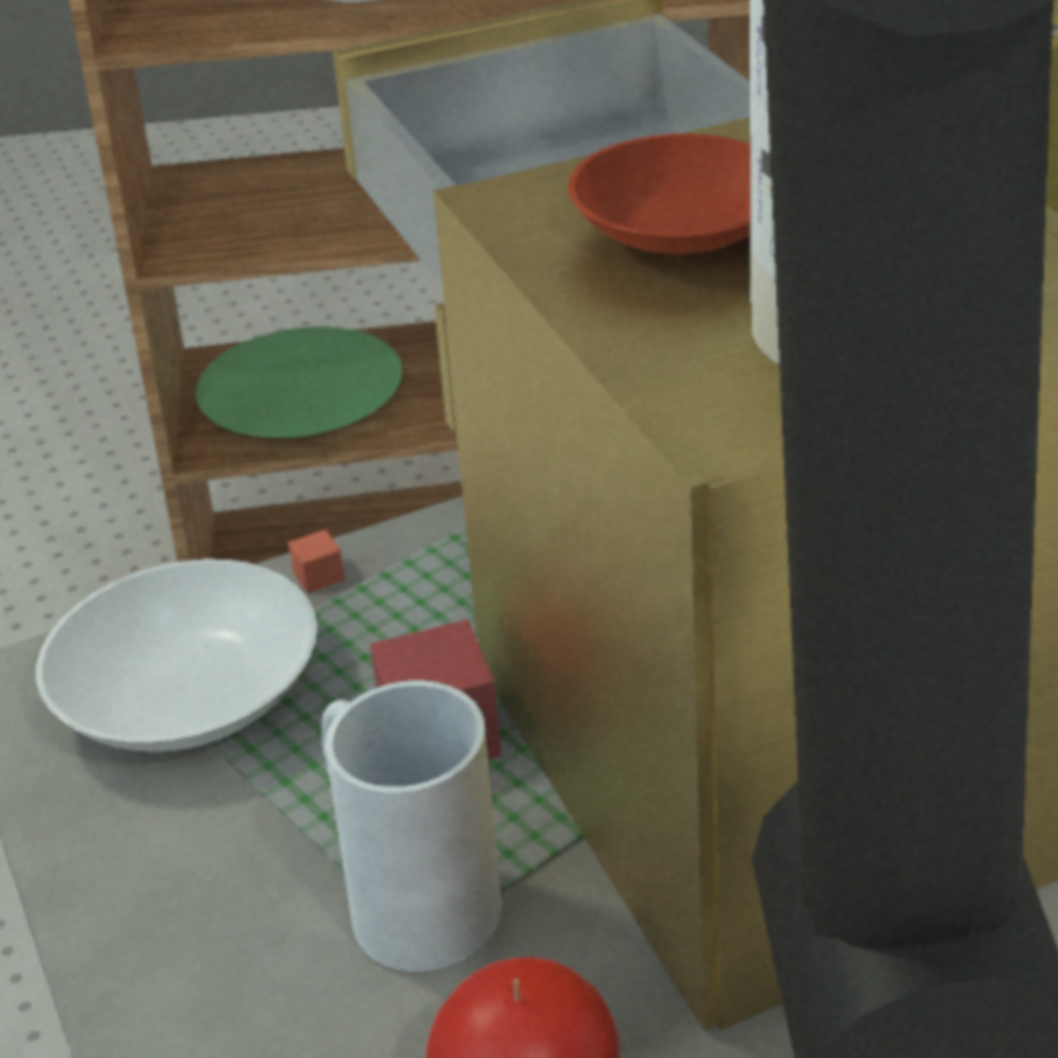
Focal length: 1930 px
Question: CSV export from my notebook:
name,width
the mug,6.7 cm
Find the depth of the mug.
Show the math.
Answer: Real span = 6.7 cm, as given
Opposite edges: (340, 837), (493, 815)
Span in the image = √((493 - 340)² + (837 - 815)²) = 155 px
Distance = focal length · real span / span in the image = 1930 · 6.7 / 155 = 83.4 cm
